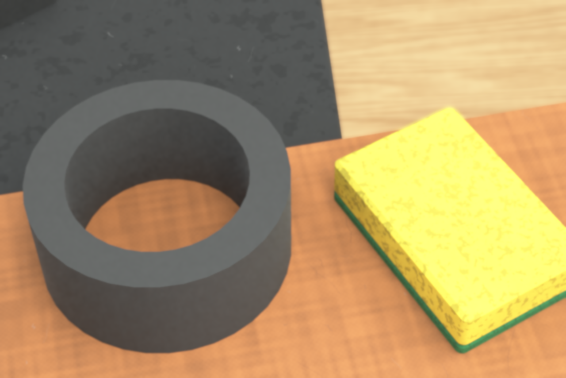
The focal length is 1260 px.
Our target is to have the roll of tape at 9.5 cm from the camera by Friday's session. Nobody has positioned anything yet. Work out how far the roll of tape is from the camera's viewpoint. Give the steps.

True size ≈ 10.6 cm
Endpoints: (28, 218), (291, 215)
Size in the image = √((291 - 28)² + (218 - 215)²) = 263 px
Depth = focal length × true size / size in the image = 1260 × 10.6 / 263 = 50.8 cm
